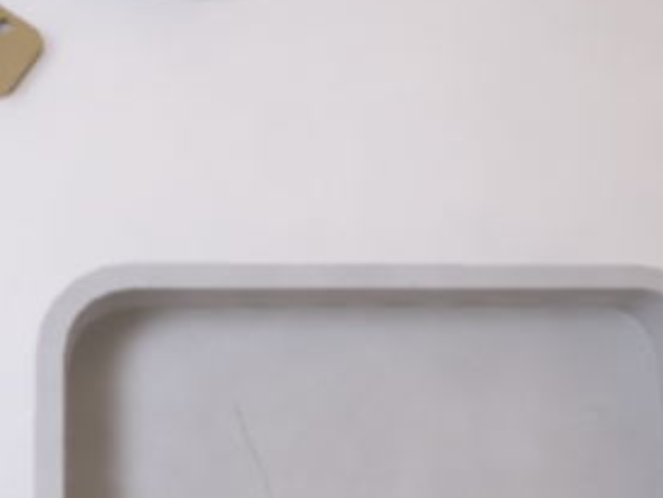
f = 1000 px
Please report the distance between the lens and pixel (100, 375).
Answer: About 23 centimetres.
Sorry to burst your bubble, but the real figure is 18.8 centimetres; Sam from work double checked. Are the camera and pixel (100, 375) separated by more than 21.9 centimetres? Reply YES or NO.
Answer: NO.
